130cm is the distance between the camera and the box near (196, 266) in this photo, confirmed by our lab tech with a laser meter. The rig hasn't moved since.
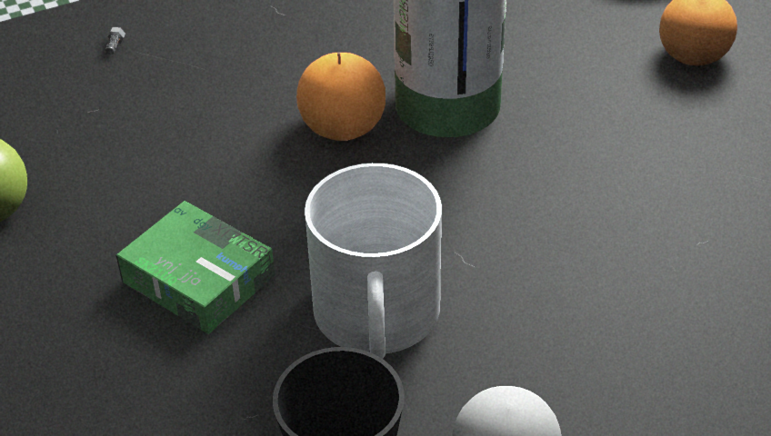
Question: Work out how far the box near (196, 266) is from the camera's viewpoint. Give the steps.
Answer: Depth = 130.0 cm (as stated)
No estimate is needed, so the answer is 130.0 cm.
